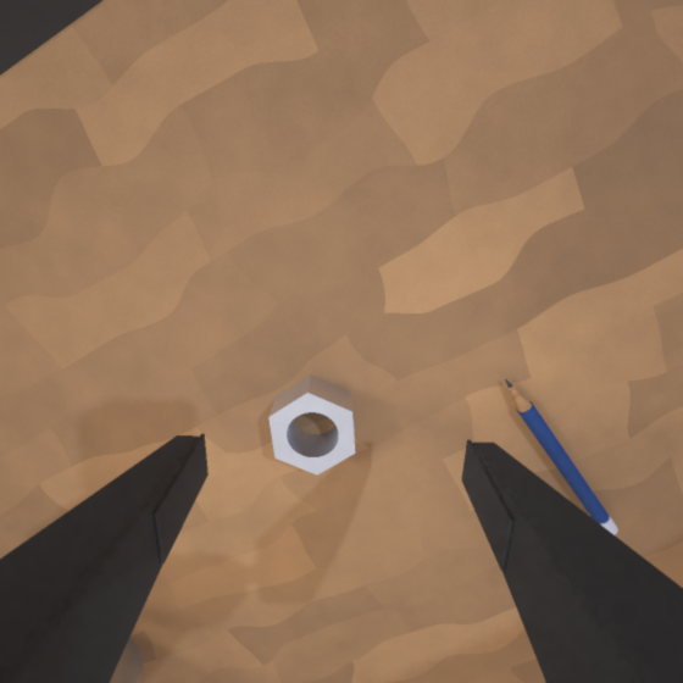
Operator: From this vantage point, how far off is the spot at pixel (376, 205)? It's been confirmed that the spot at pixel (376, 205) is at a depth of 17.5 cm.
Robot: 17.5 cm
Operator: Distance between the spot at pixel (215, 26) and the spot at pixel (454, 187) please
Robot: 11.2 cm
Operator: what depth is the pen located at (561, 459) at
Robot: 20.6 cm
